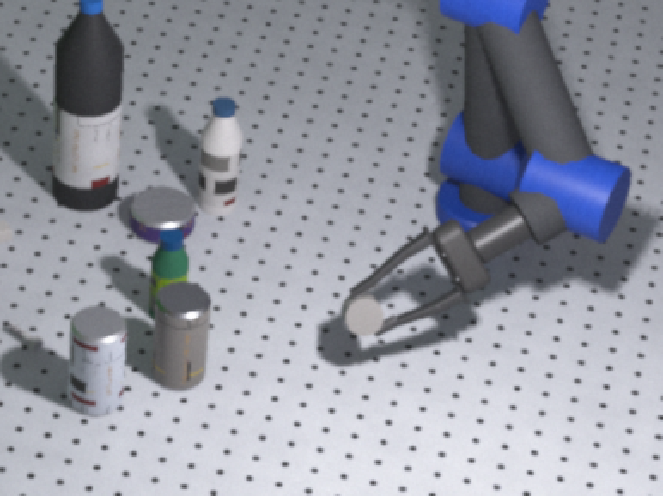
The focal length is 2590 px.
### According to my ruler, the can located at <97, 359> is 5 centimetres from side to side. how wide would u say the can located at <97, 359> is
5 centimetres

